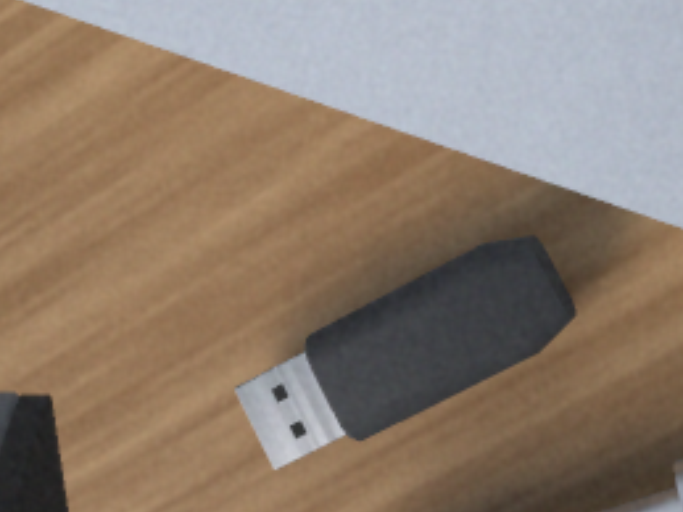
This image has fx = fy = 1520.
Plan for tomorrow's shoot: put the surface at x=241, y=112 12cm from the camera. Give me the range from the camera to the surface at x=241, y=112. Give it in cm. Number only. 20.5
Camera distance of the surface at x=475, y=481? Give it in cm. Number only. 20
